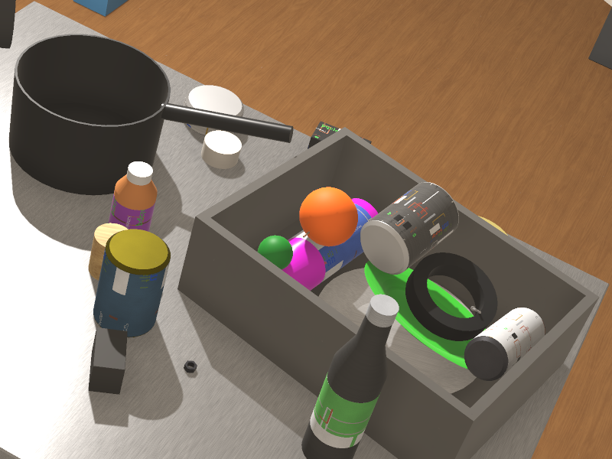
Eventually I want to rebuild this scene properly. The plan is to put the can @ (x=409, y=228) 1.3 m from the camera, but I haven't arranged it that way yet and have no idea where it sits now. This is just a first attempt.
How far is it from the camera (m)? 1.53
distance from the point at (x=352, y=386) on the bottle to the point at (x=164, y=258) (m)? 0.27
